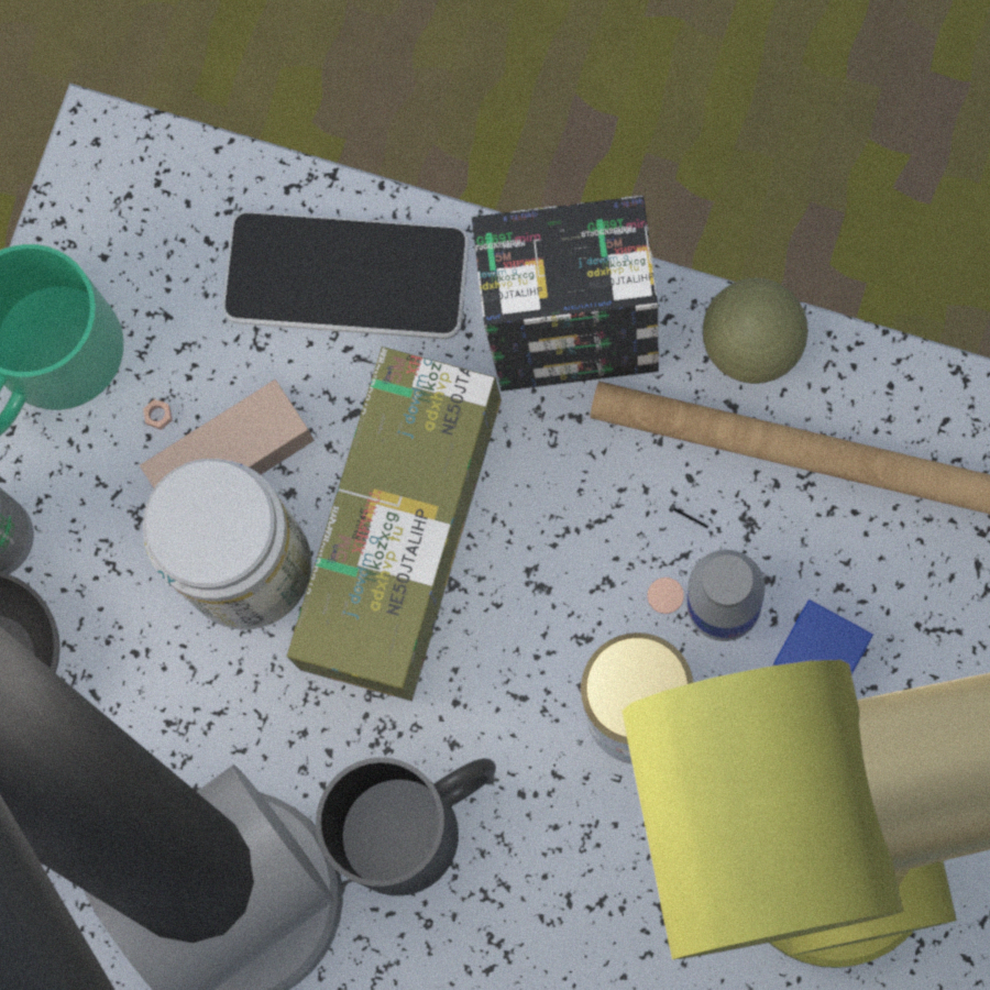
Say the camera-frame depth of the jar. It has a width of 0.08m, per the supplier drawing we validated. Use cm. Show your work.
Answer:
True size ≈ 8.0 cm (as stated)
Edges: (179, 592), (276, 495)
Size in the image = sqrt((276 - 179)^2 + (592 - 495)^2) = 137 px
Focal length ≈ 2700 px
Distance = focal length * true size / size in the image = 2700 * 8.0 / 137 = 157.7 cm
